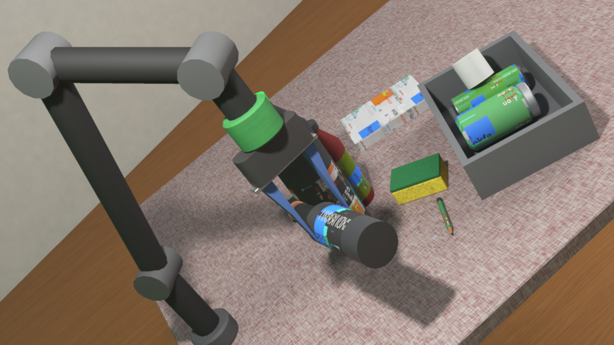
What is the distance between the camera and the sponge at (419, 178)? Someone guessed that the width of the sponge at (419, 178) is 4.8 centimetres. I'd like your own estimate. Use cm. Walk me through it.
Actual size ≈ 6.4 cm
Endpoints: (413, 162), (424, 196)
Apparent size = √((424 − 413)² + (196 − 162)²) = 36 px
Focal length ≈ 730 px
Distance from the camera = focal length × actual size / apparent size = 730 × 6.4 / 36 = 129.8 cm
